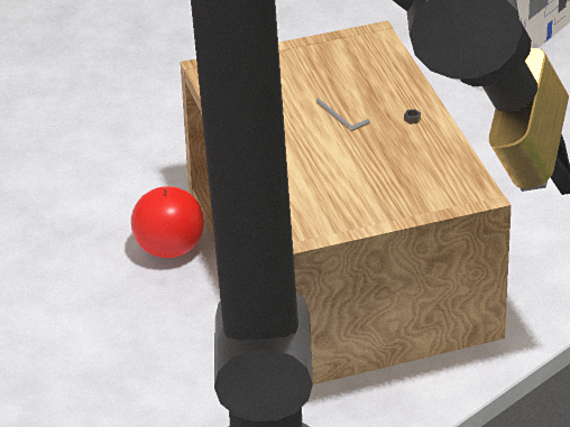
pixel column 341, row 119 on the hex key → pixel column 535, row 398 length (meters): 1.2
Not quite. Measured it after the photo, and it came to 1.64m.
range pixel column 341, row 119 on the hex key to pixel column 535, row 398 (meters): 1.64
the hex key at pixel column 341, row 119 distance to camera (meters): 3.36
